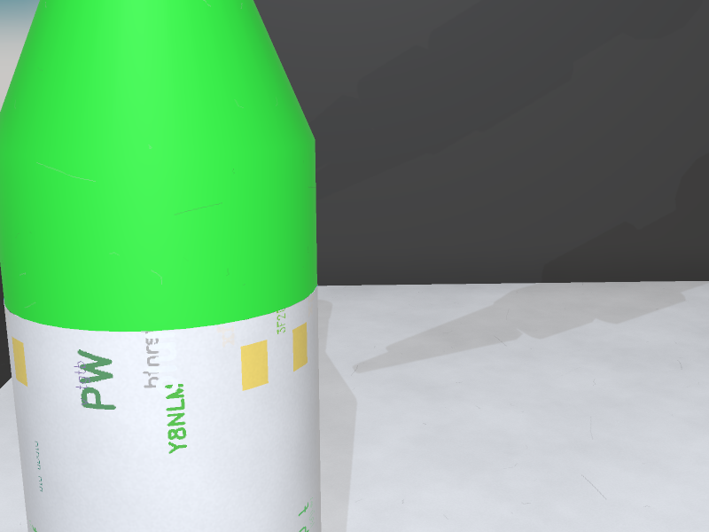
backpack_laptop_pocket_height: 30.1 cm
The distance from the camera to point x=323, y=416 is 50 cm.
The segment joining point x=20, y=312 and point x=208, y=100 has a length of 6.3 cm.
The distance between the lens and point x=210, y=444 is 18.3 cm.
